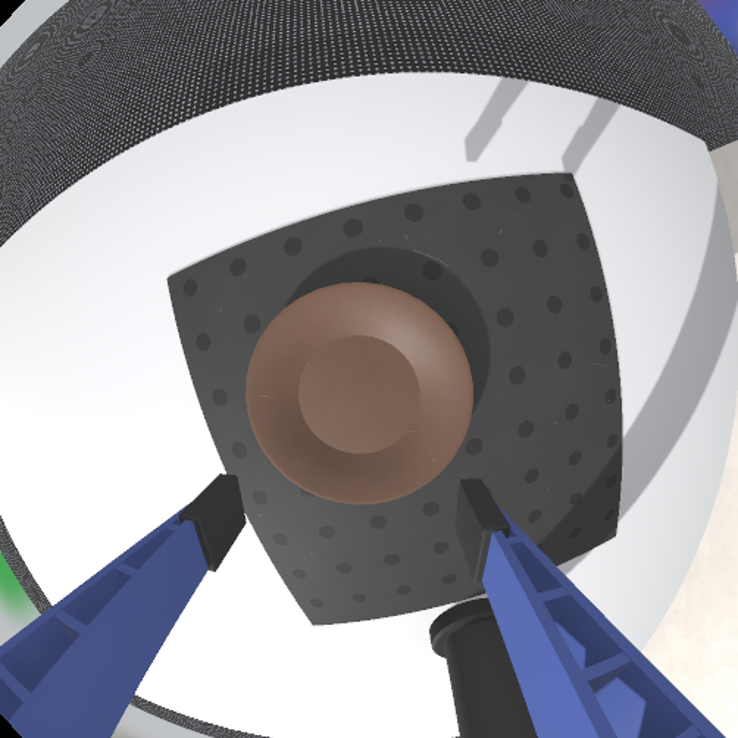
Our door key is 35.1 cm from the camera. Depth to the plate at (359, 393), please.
~20.4 cm.

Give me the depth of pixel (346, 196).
~19.1 cm.

